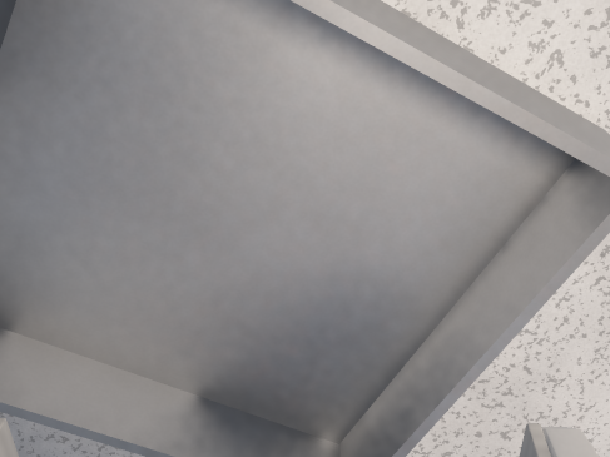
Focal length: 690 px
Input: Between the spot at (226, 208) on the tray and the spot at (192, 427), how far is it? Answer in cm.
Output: ~6.8 centimetres.
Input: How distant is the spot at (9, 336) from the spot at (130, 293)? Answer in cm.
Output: ~3.7 centimetres.
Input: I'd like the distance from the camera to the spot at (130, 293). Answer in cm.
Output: ~18.8 centimetres.
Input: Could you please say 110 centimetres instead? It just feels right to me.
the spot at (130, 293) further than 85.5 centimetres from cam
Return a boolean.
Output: False
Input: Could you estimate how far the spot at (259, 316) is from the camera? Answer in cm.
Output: ~19.4 centimetres.
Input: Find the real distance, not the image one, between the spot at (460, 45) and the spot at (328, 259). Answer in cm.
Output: ~6.4 centimetres.
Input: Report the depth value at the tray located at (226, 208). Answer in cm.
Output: ~17.4 centimetres.
